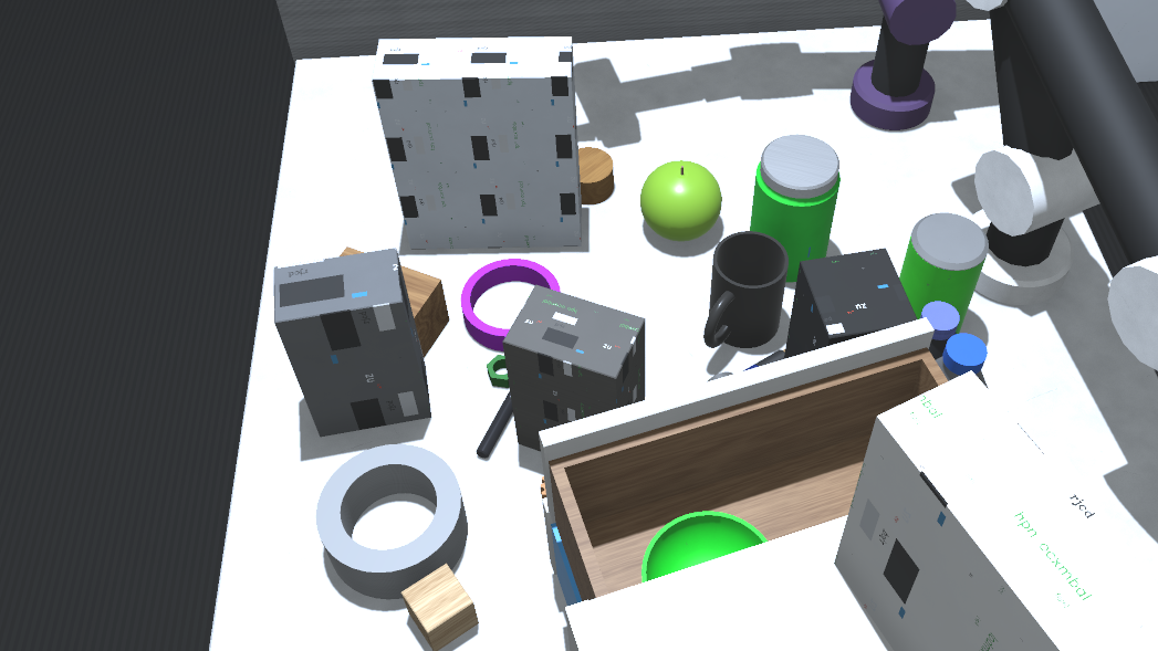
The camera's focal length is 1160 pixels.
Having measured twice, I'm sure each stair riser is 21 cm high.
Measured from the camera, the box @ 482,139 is 104 cm away.
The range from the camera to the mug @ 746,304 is 103 cm.
